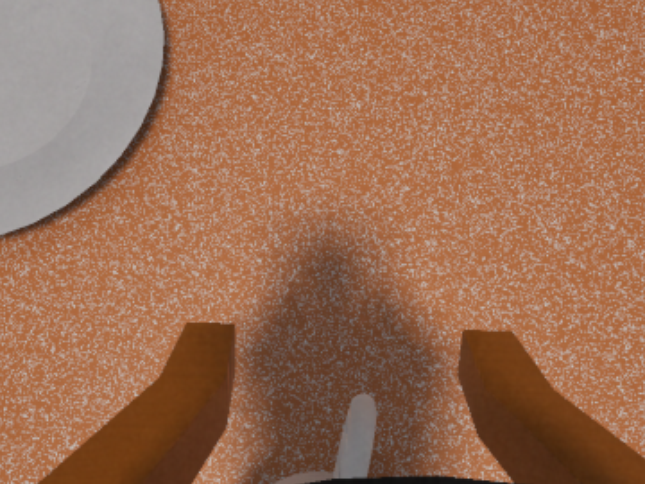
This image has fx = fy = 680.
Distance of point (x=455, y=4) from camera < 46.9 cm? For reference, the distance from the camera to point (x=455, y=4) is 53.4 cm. nope
